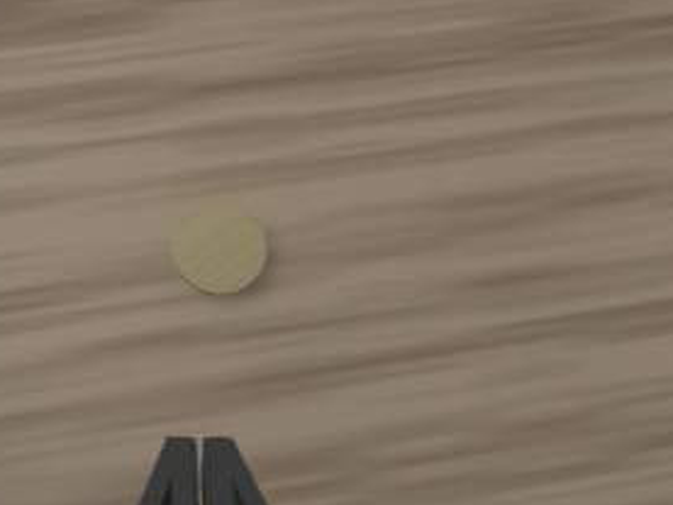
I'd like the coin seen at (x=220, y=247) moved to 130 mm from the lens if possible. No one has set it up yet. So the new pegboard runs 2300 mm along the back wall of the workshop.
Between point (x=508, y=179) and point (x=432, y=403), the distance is 63 mm.
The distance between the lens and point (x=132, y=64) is 242 mm.
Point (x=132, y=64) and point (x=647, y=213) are 142 mm apart.
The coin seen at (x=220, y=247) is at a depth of 233 mm.
